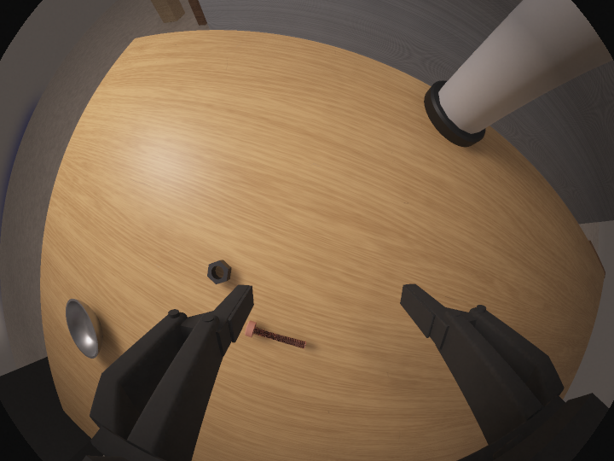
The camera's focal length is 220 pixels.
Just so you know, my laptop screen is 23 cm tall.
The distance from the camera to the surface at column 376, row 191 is 20 cm.
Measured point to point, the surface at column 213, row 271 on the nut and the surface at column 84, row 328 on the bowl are 25 cm apart.
